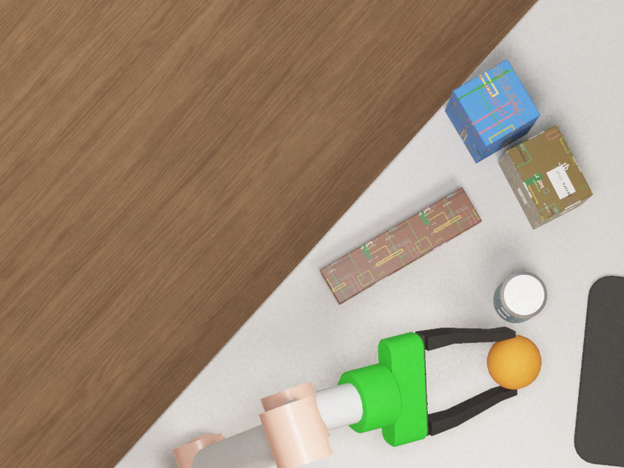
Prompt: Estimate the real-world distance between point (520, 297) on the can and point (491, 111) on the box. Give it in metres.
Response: Measured point to point, point (520, 297) on the can and point (491, 111) on the box are 0.22 metres apart.

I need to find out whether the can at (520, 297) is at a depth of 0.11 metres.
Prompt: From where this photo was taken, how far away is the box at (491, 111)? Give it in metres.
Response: Measured from the camera, the box at (491, 111) is 3.29 metres away.

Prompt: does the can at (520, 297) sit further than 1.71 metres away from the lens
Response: yes

